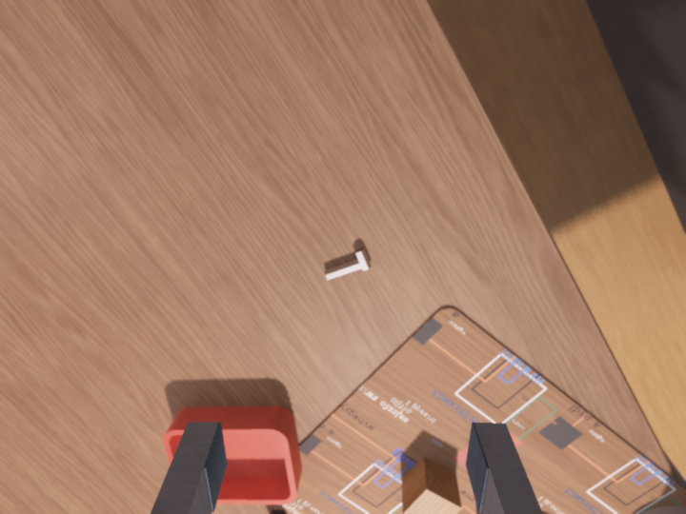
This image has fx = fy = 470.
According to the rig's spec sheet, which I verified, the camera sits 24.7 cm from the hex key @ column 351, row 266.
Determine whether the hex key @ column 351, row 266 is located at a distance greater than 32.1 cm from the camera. nope
